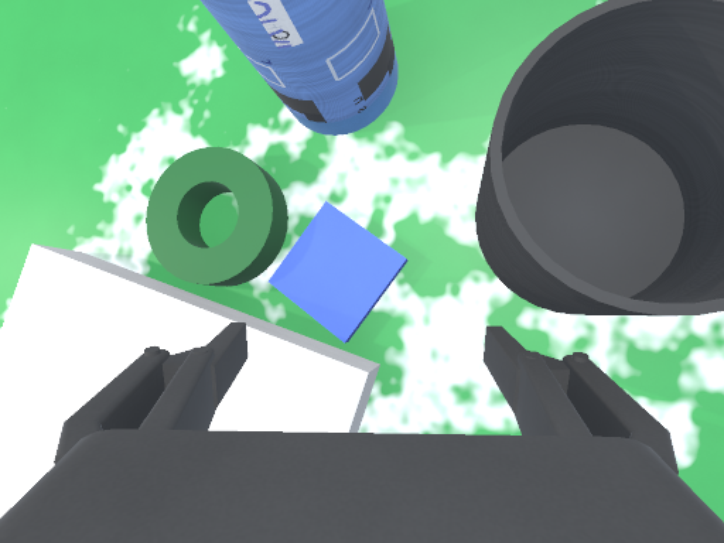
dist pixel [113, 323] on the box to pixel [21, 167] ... 134 millimetres
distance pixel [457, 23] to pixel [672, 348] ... 173 millimetres
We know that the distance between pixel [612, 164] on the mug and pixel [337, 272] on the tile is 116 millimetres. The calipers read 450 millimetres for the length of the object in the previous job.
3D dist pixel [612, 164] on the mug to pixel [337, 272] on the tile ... 116 millimetres
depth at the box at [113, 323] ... 178 millimetres
